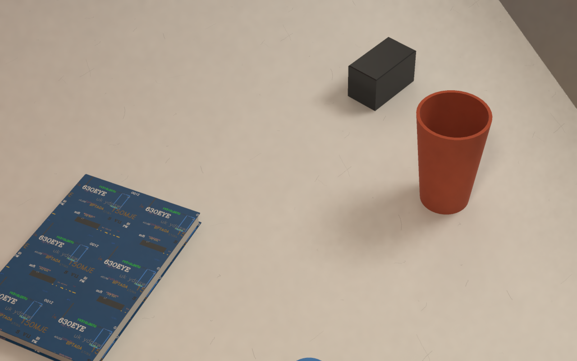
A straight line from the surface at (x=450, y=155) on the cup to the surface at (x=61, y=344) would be 14.2 inches long.
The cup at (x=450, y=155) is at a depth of 33.3 inches.
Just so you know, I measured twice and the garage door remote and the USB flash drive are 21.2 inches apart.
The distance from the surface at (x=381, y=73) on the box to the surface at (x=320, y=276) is 9.4 inches.
